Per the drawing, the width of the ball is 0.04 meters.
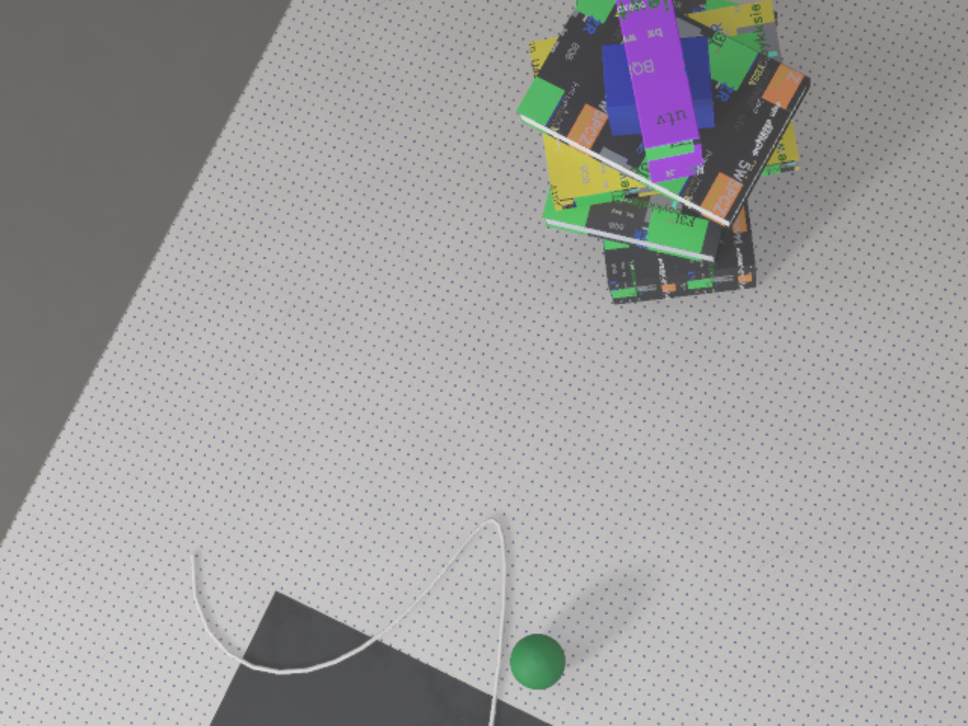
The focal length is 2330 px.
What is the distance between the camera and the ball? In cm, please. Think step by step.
Actual span = 4.0 cm, as given
Endpoints: (510, 661), (564, 661)
Span in the image = 564 - 510 = 54 px
Distance = focal length × actual span / span in the image = 2330 × 4.0 / 54 = 172.6 cm
